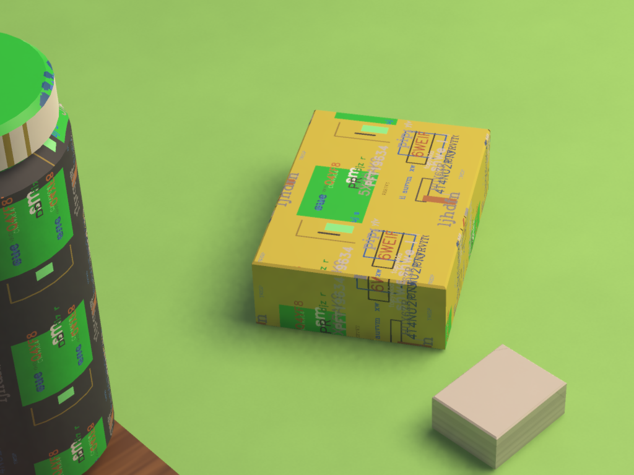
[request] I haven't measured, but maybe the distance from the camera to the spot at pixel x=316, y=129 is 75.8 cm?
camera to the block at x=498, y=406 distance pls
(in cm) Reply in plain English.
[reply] 57.9 cm from the camera.
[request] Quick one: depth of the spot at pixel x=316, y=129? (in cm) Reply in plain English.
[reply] About 67.4 cm.
